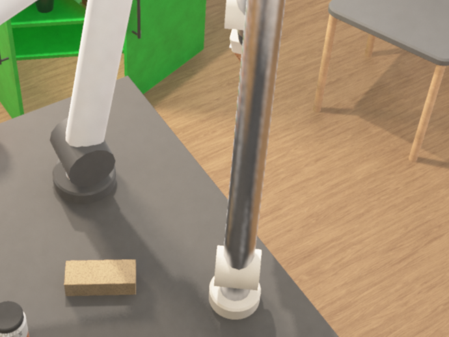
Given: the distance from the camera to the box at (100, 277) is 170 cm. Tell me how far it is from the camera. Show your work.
Depth = 170.0 cm (your figure)
No estimate is needed, so the answer is 170.0 cm.
